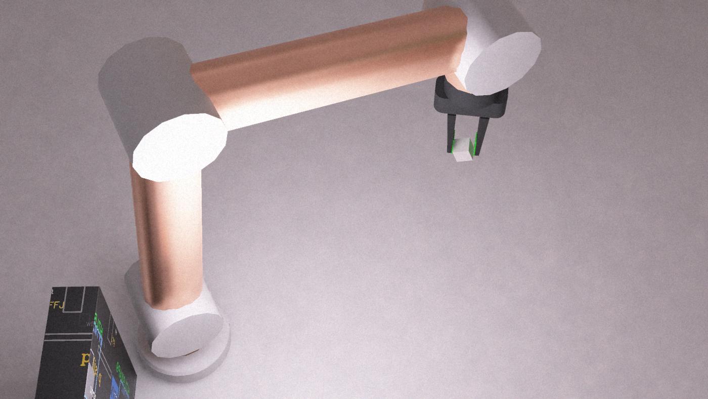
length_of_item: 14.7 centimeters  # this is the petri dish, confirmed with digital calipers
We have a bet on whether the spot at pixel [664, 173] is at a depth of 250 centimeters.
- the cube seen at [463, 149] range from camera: 146.3 centimeters
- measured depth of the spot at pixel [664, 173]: 172.5 centimeters
